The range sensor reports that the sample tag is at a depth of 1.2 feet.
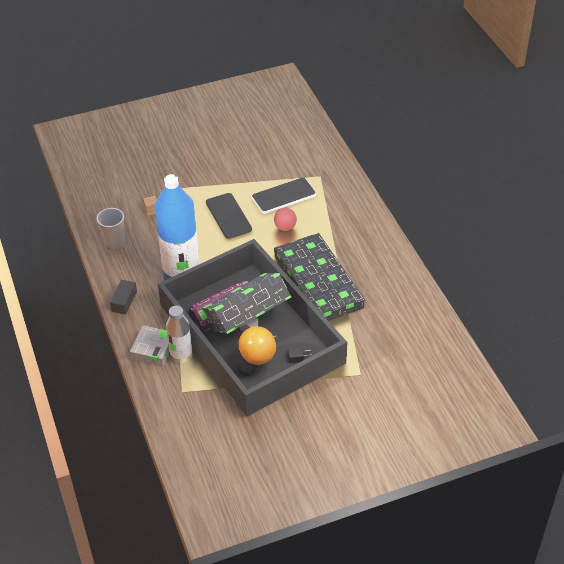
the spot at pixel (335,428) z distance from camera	7.7 feet
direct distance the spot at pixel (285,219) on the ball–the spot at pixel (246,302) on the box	1.2 feet
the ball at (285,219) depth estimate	8.9 feet
